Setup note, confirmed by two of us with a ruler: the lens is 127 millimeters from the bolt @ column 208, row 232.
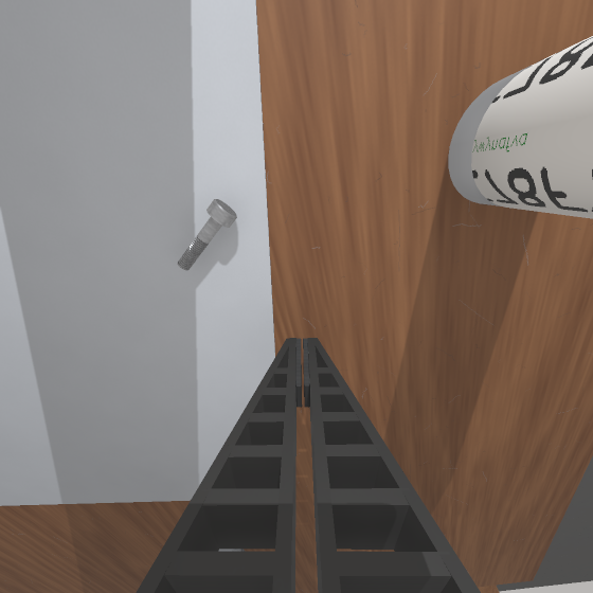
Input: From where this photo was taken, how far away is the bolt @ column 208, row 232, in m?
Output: You said it's 0.127 meters.
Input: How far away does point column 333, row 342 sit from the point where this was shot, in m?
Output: It's 0.174 meters away.
